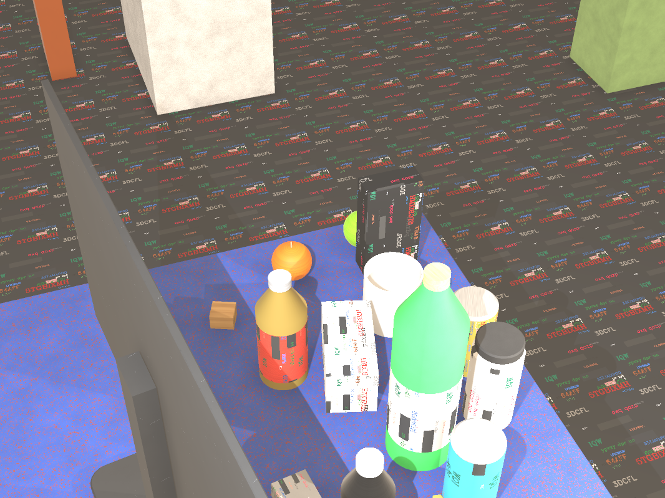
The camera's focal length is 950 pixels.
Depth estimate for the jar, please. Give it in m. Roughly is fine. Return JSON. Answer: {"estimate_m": 1.18}
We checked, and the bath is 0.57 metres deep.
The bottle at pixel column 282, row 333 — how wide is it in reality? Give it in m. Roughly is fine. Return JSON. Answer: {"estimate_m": 0.07}
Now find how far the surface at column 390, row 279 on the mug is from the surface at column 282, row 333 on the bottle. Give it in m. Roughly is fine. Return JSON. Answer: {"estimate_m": 0.25}
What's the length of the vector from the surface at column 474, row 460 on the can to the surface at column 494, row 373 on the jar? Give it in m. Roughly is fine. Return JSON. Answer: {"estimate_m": 0.13}
